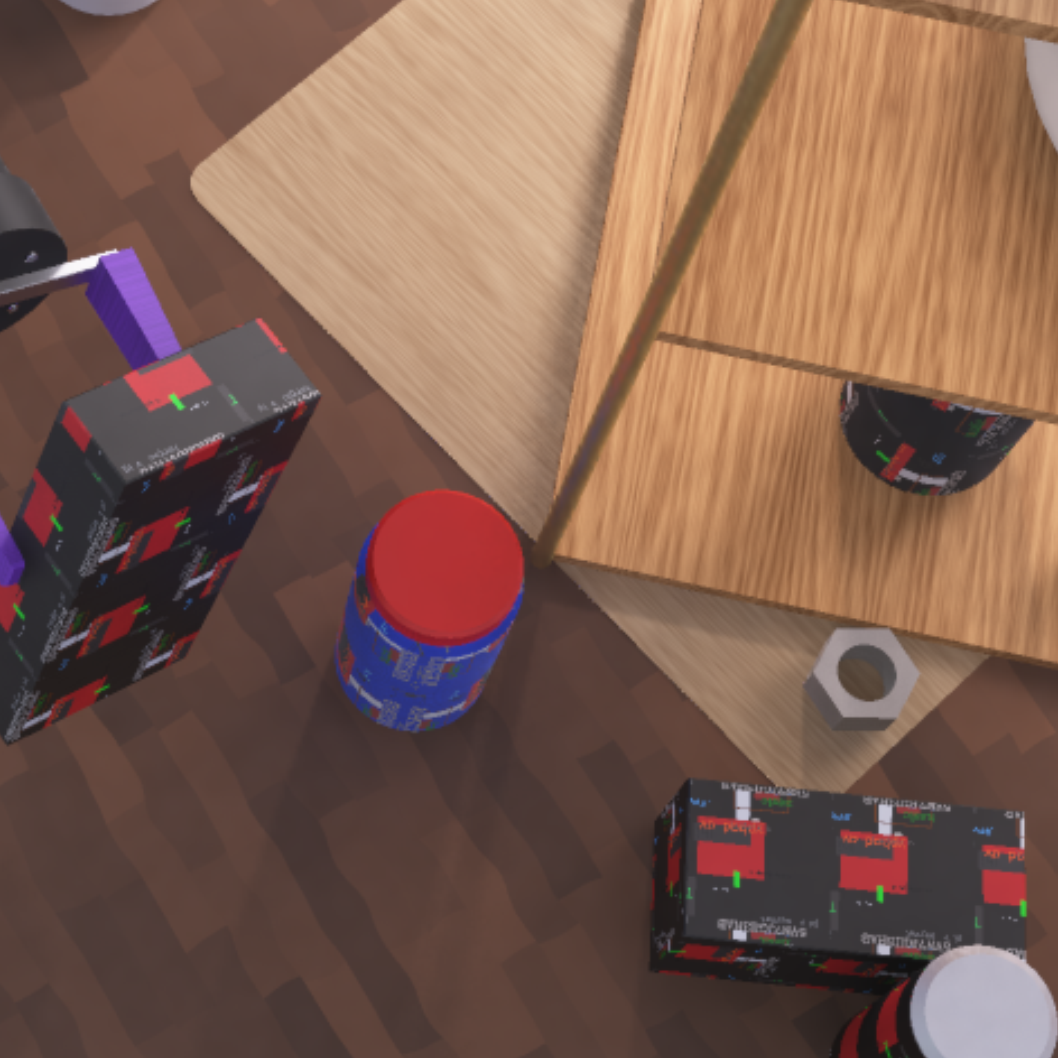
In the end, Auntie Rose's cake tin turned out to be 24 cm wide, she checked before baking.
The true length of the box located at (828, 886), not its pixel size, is 14 cm.
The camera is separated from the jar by 112 cm.
